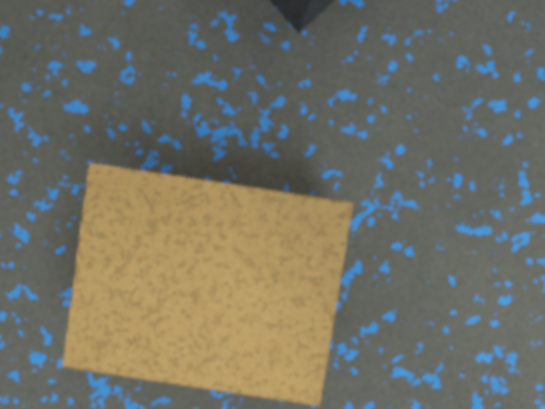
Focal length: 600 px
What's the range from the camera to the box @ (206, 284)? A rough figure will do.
21cm
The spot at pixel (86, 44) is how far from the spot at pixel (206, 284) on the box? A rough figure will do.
13cm
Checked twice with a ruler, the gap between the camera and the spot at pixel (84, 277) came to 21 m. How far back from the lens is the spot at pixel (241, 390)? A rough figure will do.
21cm
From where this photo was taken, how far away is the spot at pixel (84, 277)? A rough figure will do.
It looks closer to 21cm, so I'd double-check that 21 m.
